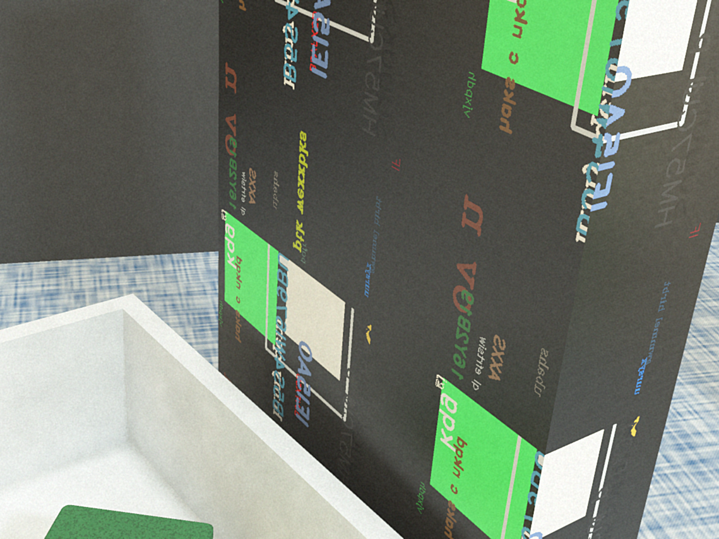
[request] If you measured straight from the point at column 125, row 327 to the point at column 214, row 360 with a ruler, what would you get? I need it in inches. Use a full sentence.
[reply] The straight-line distance between the point at column 125, row 327 and the point at column 214, row 360 is 4.2 inches.
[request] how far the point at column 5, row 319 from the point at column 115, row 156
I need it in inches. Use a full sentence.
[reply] Measured in 3D, the distance from the point at column 5, row 319 to the point at column 115, row 156 is 4.7 inches.
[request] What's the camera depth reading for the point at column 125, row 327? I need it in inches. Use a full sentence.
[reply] The distance from the camera to the point at column 125, row 327 is 17.9 inches.
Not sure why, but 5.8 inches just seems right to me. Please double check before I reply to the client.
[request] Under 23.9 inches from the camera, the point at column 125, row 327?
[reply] Yes
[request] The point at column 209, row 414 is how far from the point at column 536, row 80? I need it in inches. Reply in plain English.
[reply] Straight-line distance, the point at column 536, row 80 to the point at column 209, row 414: 8.4 inches.
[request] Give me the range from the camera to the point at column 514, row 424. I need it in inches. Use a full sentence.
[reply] The point at column 514, row 424 is at a depth of 11.3 inches.
